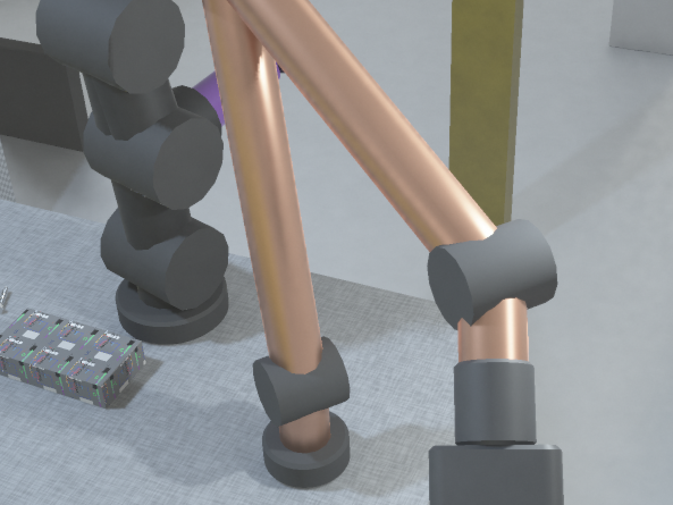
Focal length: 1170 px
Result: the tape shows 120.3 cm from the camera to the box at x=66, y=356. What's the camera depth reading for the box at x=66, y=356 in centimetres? 120.3 cm from the camera.
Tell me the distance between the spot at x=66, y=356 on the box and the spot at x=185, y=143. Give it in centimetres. It comes to 26.6 cm.
